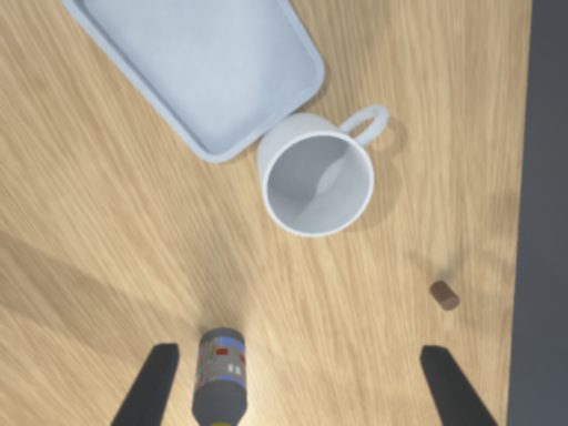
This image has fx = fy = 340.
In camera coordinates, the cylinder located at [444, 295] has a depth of 39.8 cm.
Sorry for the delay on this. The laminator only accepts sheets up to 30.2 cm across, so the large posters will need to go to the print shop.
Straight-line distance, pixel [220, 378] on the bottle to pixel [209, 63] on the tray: 29.9 cm.
